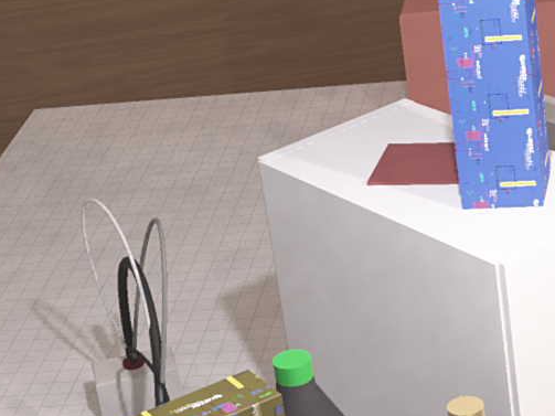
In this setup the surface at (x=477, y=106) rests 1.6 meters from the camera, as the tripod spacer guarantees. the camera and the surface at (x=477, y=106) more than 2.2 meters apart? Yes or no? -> No
